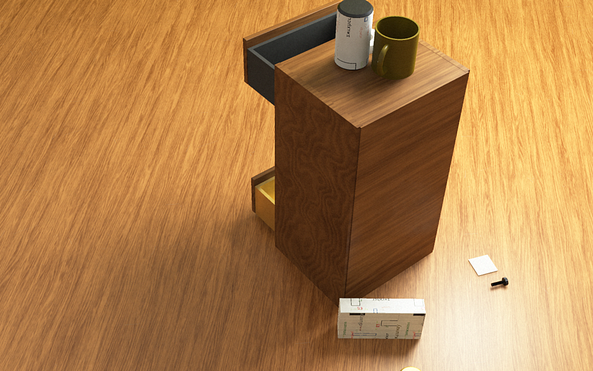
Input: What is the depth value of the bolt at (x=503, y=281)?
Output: 1.8 m
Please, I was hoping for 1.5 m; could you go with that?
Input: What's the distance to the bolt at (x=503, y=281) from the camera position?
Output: 1.8 m
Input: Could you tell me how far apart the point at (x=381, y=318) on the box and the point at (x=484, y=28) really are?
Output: 1.3 m
